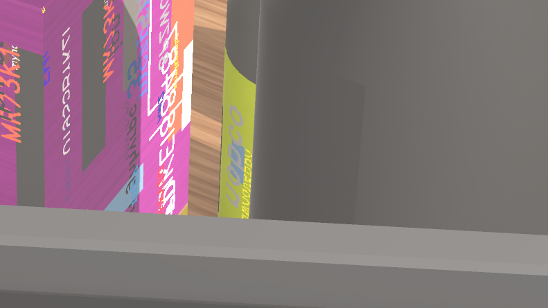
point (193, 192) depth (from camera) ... 39.9 in
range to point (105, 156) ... 33.3 in
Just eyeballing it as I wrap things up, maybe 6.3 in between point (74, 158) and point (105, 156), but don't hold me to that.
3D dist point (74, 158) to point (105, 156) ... 0.9 in
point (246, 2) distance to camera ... 35.9 in
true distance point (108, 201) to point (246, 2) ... 3.6 in
